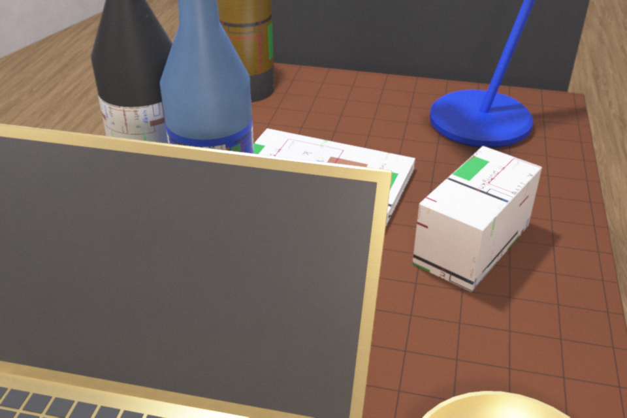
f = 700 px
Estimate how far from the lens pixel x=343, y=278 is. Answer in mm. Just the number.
504
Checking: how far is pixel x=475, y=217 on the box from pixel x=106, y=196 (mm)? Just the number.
317
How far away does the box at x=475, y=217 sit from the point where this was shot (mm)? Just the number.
629
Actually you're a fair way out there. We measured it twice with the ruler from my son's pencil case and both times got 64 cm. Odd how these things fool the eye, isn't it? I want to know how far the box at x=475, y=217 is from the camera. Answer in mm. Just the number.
640
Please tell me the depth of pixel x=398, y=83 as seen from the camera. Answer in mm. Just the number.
1021
